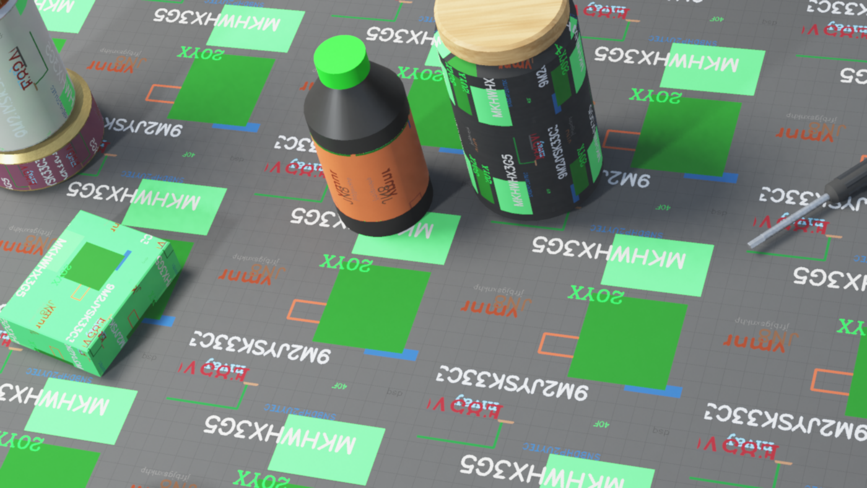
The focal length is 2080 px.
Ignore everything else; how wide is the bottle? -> around 5.9 centimetres
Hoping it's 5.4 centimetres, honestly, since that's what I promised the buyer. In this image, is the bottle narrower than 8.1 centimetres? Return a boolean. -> true
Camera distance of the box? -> around 123.7 centimetres
